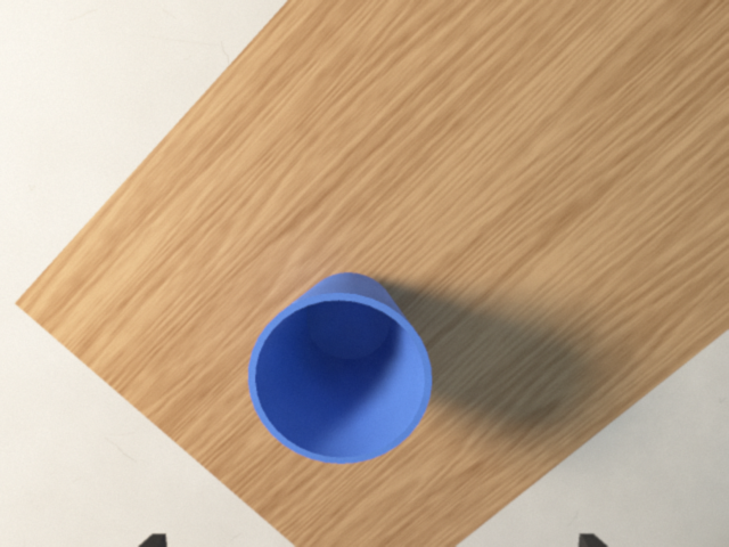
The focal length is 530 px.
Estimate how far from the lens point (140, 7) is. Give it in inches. 10.6in, roughly.
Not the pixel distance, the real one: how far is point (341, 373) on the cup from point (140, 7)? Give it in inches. Estimated: 8.5in.
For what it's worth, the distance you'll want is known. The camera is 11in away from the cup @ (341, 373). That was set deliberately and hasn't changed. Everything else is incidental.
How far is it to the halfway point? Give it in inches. That would be 5.5in.
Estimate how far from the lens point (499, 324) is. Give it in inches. 11.5in.
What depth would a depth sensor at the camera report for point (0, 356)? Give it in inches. The depth is 11.8in.
